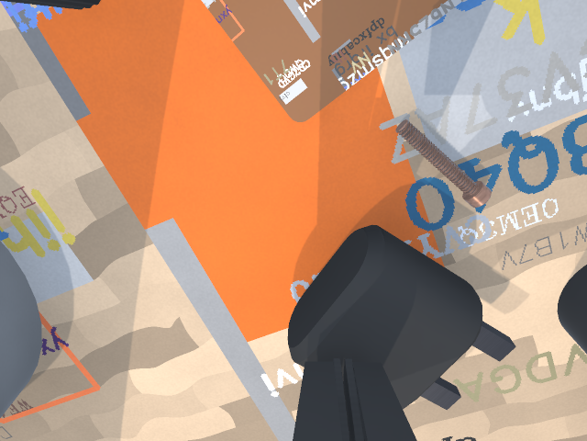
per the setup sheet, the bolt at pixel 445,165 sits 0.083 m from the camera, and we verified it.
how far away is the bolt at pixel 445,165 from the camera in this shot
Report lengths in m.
0.083 m.
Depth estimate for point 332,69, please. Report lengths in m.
0.079 m.
